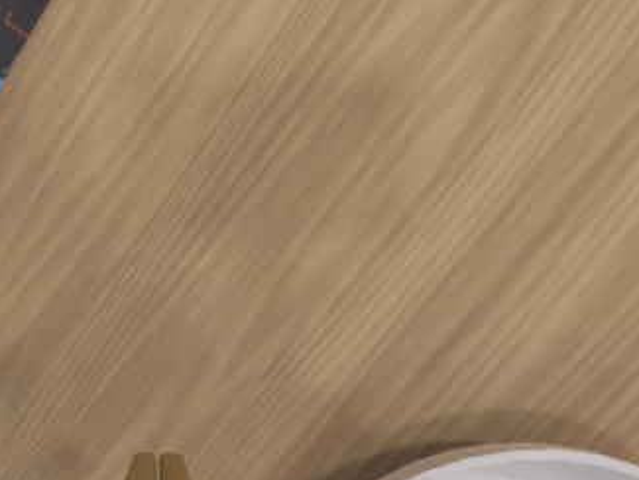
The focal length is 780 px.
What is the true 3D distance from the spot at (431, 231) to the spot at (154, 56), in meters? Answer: 0.09 meters.
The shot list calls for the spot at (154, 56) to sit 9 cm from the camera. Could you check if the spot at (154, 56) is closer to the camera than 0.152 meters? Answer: No.
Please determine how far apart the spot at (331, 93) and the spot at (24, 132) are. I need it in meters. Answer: 0.081 meters.
